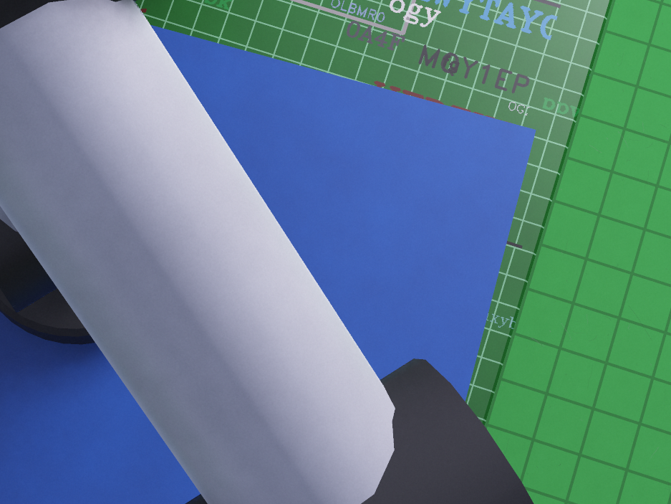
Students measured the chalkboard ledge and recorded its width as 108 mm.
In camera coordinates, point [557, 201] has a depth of 1932 mm.
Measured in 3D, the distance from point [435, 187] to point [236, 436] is 531 mm.
